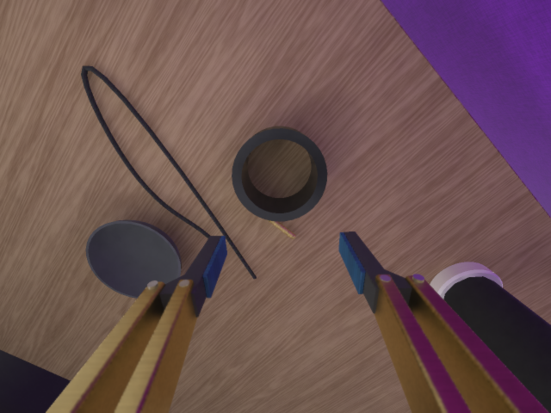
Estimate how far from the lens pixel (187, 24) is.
Around 8.6 inches
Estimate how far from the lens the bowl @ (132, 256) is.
Around 12.4 inches
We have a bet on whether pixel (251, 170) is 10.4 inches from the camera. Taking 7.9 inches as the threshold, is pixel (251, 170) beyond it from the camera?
Yes
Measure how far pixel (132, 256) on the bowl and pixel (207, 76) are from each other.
Around 10.1 inches
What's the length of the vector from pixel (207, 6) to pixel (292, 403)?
Around 24.8 inches
